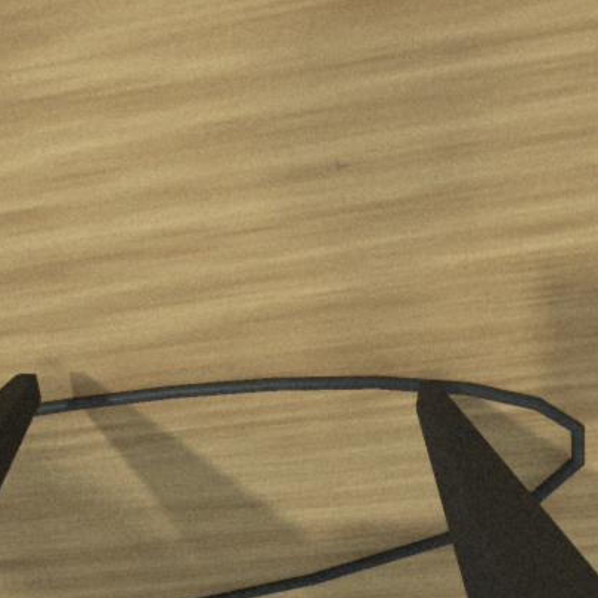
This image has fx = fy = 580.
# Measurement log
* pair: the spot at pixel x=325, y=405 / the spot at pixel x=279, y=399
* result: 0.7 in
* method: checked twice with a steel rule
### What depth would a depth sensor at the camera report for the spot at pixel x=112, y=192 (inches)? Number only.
7

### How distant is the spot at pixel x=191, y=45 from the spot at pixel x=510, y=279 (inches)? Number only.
4.9

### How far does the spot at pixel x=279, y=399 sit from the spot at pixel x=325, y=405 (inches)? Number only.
0.7

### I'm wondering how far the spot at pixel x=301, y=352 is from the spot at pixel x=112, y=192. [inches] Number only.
3.4

